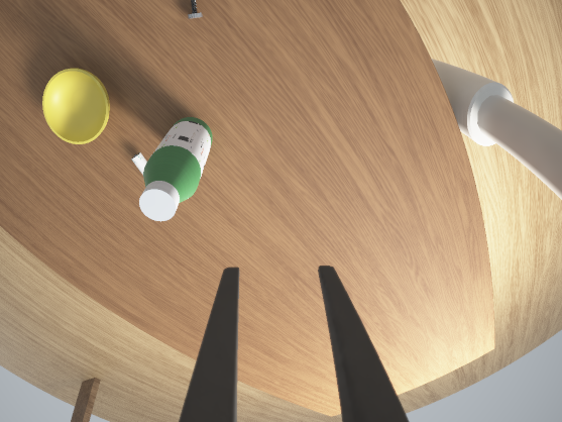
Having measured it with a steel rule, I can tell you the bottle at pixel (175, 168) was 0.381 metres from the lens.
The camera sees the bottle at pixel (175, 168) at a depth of 0.381 metres.
